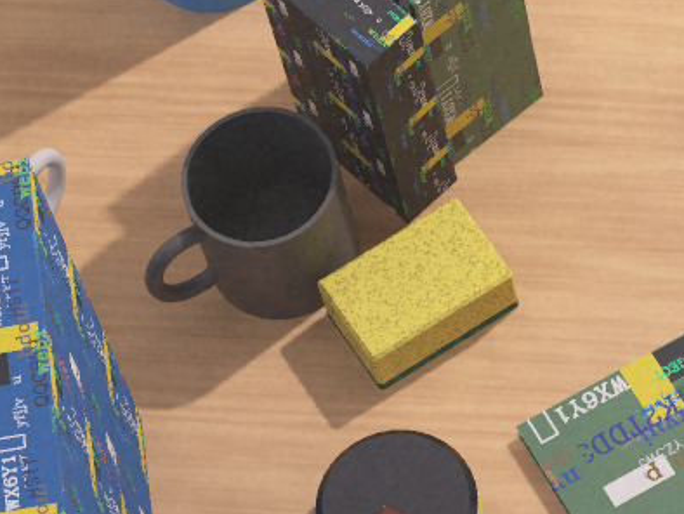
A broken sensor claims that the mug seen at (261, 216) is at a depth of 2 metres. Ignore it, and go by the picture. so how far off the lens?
Close to 2.28 metres.
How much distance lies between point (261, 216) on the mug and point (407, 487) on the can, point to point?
About 0.2 metres.
